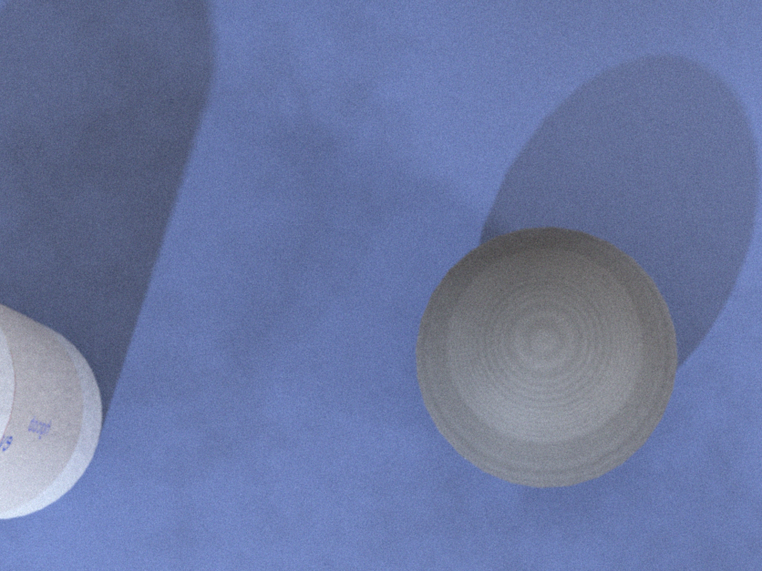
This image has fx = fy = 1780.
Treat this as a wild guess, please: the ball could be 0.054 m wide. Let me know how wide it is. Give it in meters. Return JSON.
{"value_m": 0.052}
